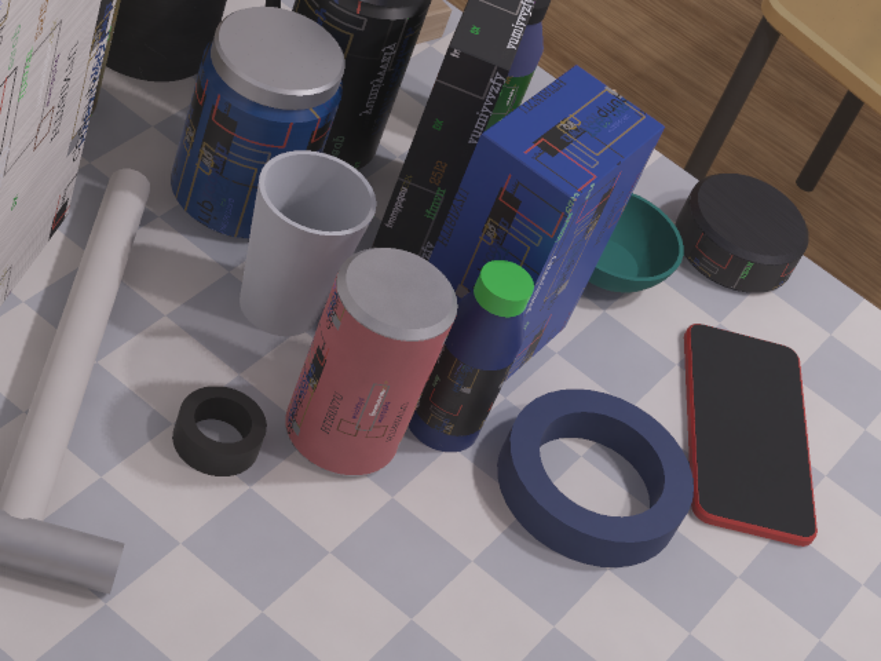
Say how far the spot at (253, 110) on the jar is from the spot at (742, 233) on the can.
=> approx. 35.1 centimetres
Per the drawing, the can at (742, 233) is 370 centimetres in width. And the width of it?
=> That 370 centimetres doesn't fit this picture. I'd estimate 8.3 centimetres.
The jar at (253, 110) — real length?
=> approx. 13.8 centimetres
